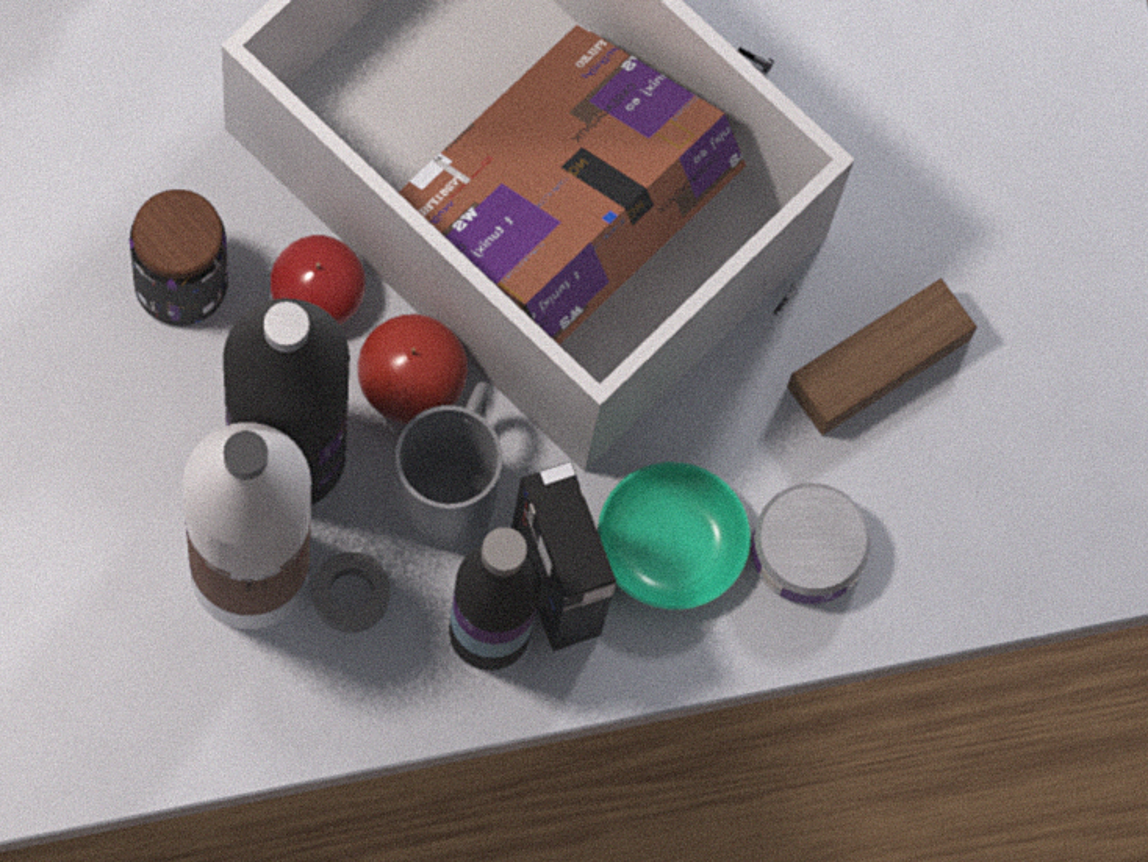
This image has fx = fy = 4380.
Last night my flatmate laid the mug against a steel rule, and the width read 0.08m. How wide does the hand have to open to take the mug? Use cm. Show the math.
Physical span = 8.0 cm (from the question)
No estimate is needed, so the answer is 8.0 cm.
